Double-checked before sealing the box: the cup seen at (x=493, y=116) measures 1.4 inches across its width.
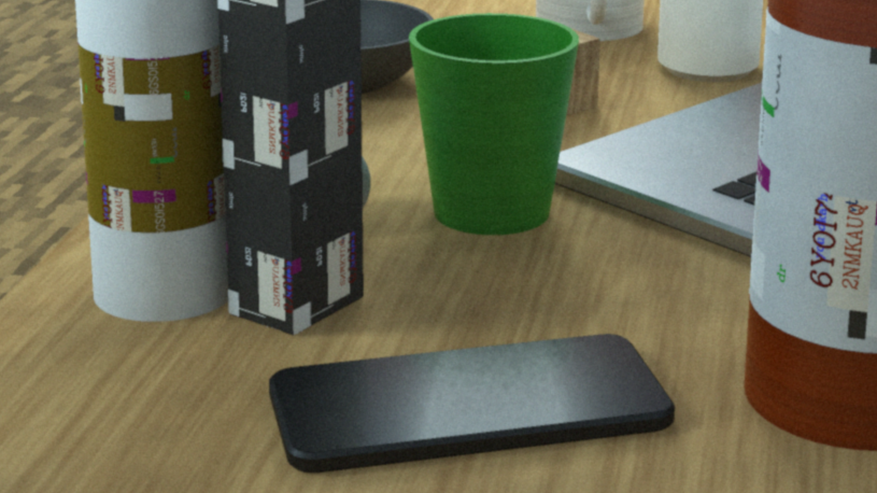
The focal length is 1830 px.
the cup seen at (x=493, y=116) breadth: 1.4 inches.
